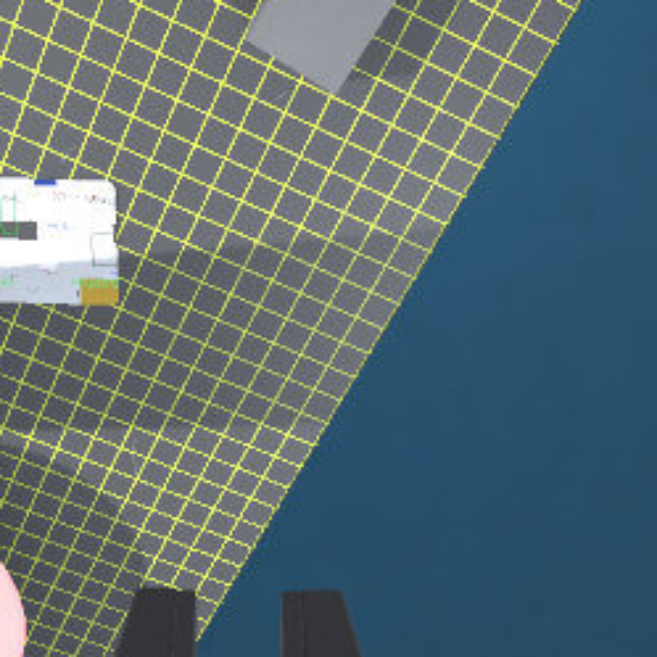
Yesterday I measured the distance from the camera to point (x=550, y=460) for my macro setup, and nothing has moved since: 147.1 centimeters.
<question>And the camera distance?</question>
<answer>147.1 centimeters.</answer>
